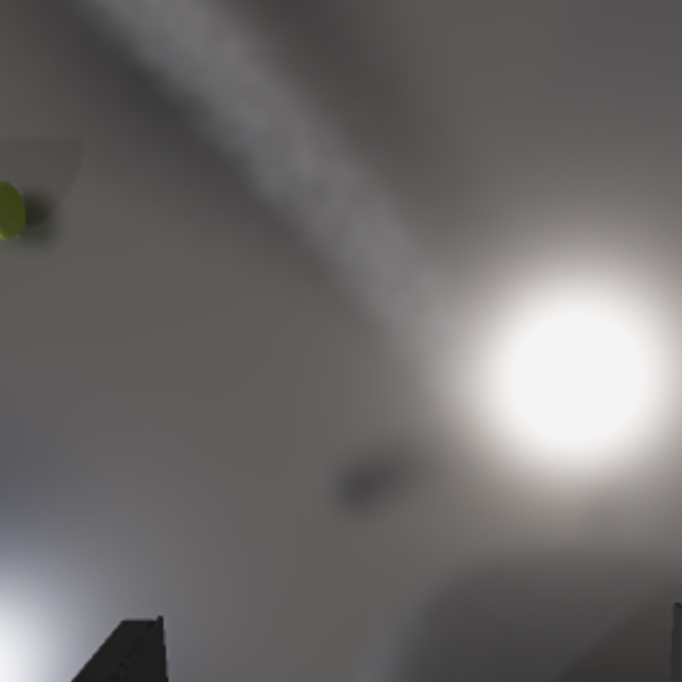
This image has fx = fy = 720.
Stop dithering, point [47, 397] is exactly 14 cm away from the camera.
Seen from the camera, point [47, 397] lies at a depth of 14 cm.
